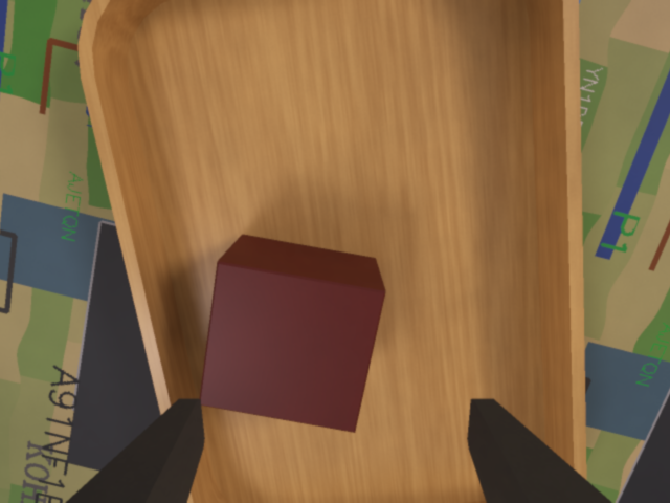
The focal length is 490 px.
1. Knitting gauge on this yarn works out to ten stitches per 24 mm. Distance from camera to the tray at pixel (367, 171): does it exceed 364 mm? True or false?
false
